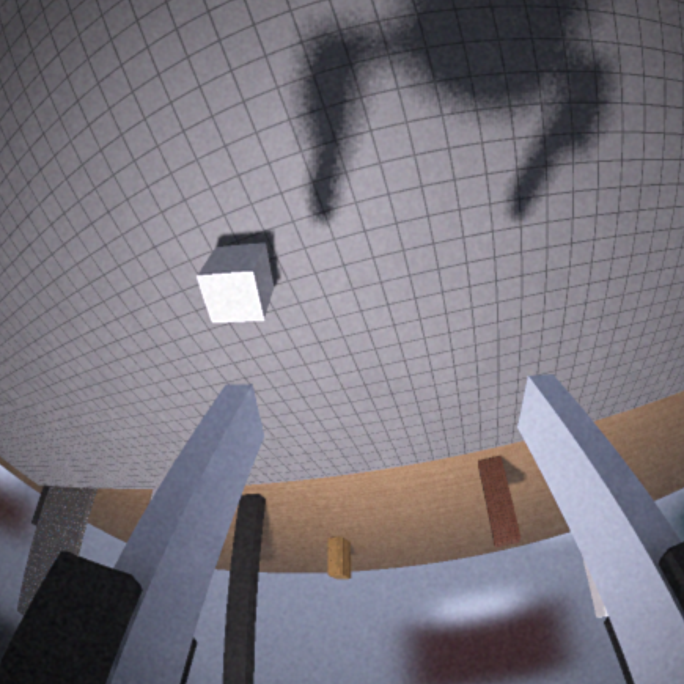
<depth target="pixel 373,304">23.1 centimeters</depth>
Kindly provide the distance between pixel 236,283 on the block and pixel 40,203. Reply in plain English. I get 17.1 centimeters.
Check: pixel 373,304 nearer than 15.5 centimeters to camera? no
